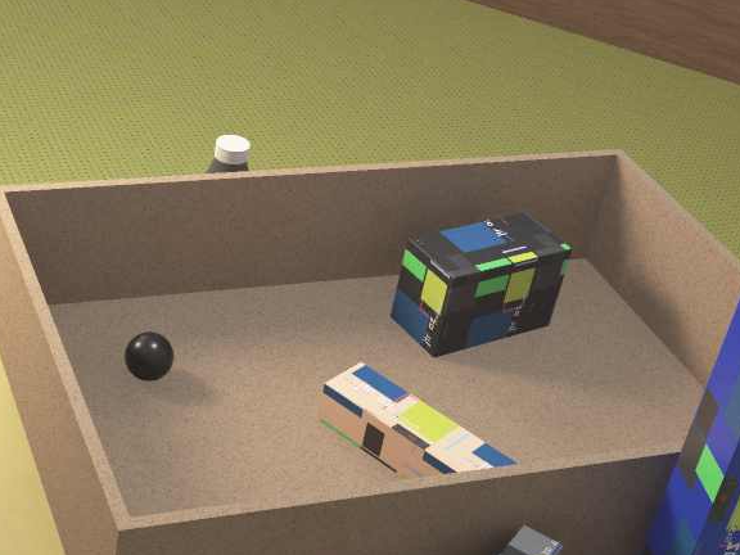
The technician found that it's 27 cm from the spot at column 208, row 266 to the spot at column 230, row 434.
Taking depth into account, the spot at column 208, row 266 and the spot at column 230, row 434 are 27 cm apart.
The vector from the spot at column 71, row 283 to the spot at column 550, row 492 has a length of 63.2 cm.
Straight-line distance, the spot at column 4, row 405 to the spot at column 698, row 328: 82.9 cm.
